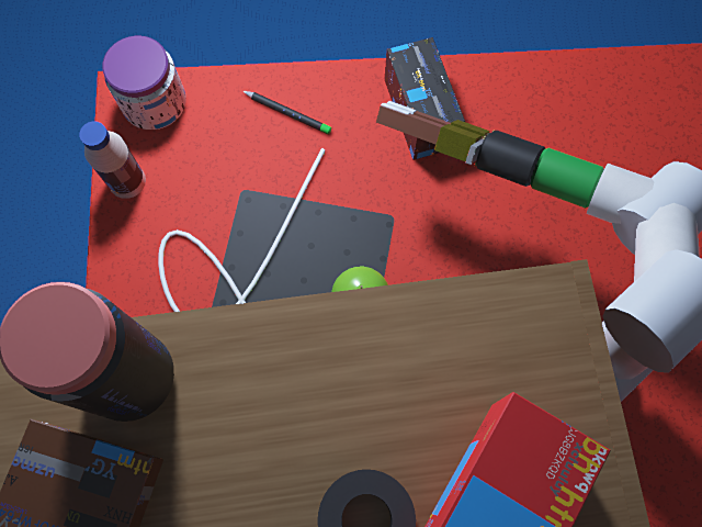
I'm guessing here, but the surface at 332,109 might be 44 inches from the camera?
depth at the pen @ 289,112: 38 inches
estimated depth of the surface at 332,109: 39 inches
